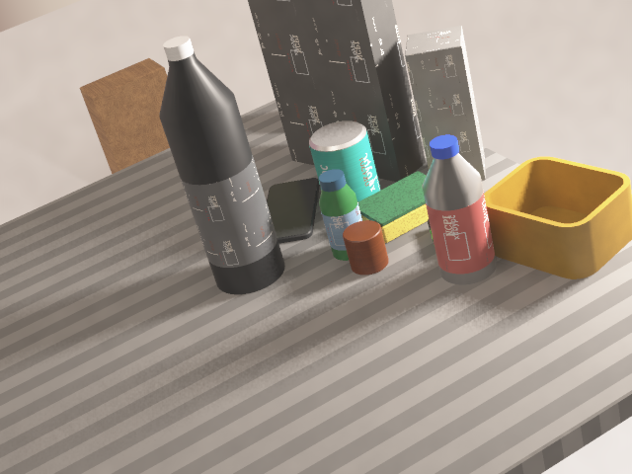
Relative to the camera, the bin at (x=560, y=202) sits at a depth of 132.3 centimeters.
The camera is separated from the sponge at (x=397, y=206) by 136.3 centimeters.
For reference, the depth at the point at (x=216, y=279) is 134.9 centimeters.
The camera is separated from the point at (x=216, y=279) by 134.9 centimeters.
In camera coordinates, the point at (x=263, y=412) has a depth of 114.1 centimeters.
